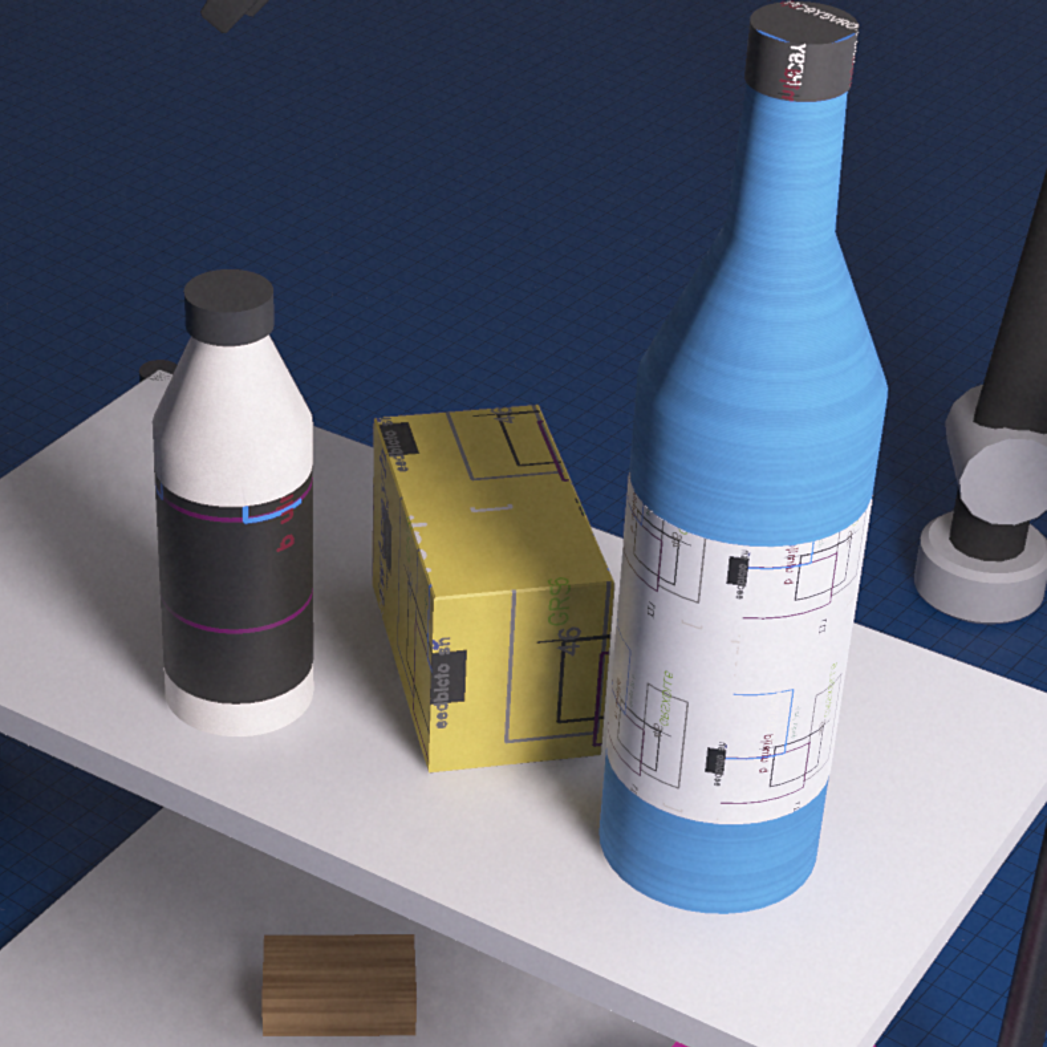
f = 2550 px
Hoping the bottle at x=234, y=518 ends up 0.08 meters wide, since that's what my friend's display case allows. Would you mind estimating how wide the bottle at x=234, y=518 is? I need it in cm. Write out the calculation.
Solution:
Distance ≈ 89.2 cm
Edge pixels: (156, 505), (312, 500)
Size in the image = sqrt((312 - 156)^2 + (505 - 500)^2) = 156 px
Actual size = distance * size in the image / focal length = 89.2 * 156 / 2550 = 5.5 cm
